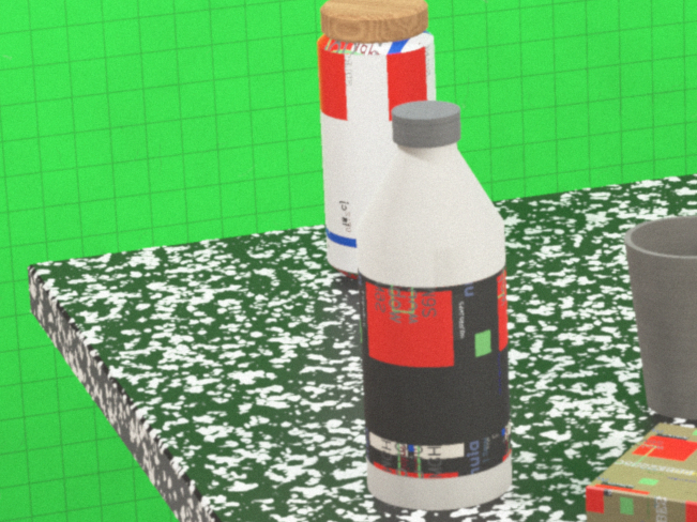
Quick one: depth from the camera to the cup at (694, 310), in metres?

roughly 1.53 m

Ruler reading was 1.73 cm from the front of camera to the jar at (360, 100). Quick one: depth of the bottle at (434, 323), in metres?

roughly 1.44 m

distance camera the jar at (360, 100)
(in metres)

That 1.73 cm doesn't fit this picture. I'd estimate 1.73 m.

